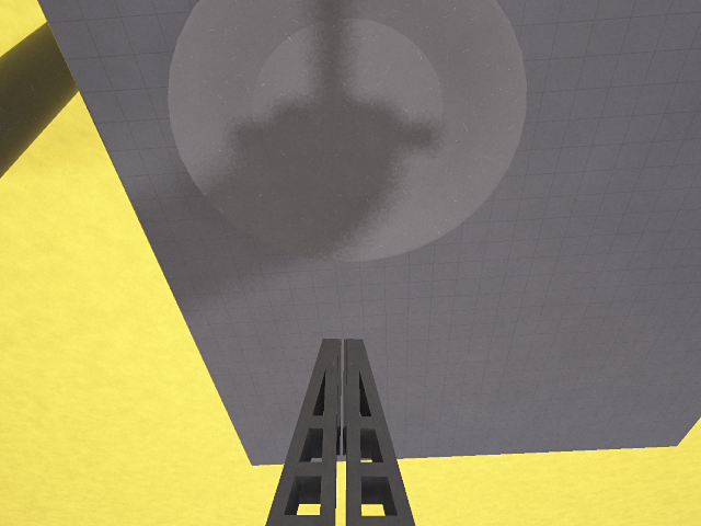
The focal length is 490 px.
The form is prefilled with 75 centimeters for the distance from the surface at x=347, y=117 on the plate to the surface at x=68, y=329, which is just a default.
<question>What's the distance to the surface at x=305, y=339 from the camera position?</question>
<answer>45.1 centimeters.</answer>
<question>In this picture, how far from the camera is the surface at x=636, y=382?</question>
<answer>About 51 centimeters.</answer>
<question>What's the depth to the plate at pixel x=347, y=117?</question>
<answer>Roughly 29.8 centimeters from the viewpoint.</answer>
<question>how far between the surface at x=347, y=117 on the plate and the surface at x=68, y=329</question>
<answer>About 185.1 centimeters.</answer>
